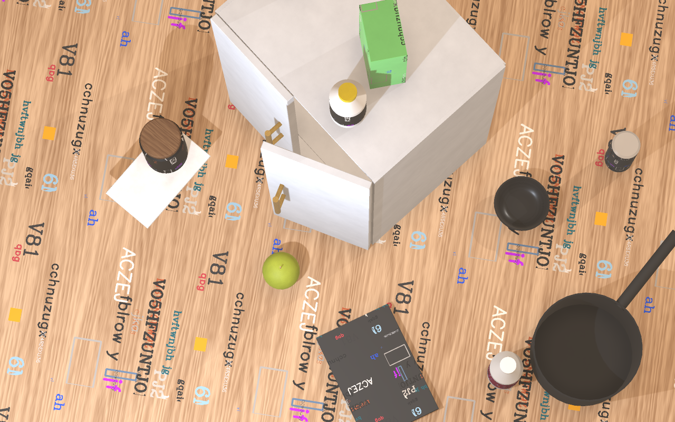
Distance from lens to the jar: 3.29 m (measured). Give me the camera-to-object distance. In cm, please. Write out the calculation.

Depth ≈ 329.0 cm (from the question)
There's nothing to calculate: the depth is 329.0 cm.
